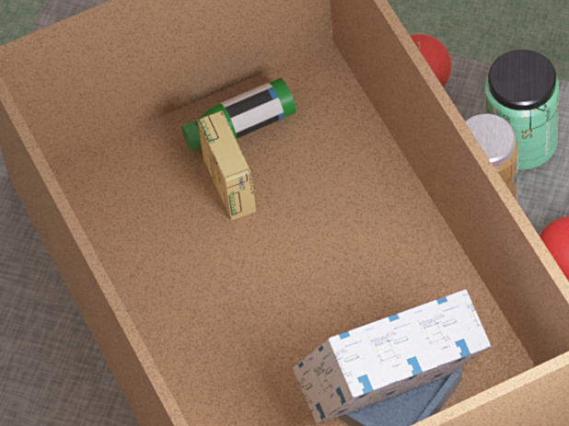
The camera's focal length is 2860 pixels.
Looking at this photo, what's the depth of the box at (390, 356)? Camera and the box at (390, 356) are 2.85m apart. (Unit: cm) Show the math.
Depth = 285.0 cm (your figure)
There's nothing to calculate: the depth is 285.0 cm.
